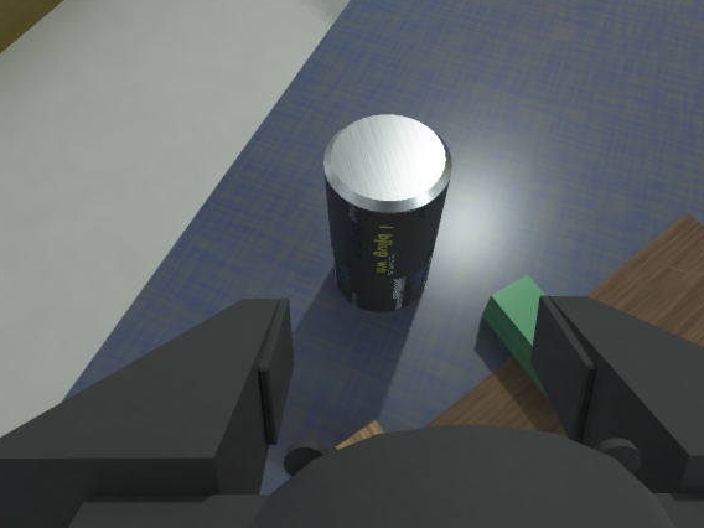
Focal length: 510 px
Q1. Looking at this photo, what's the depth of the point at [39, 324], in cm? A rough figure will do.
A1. approximately 111 centimetres

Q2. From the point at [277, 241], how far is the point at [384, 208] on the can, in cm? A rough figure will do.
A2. approximately 15 centimetres

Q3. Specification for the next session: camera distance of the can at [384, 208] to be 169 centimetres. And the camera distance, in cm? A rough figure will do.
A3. approximately 25 centimetres

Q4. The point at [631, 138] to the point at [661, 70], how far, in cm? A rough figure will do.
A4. approximately 10 centimetres

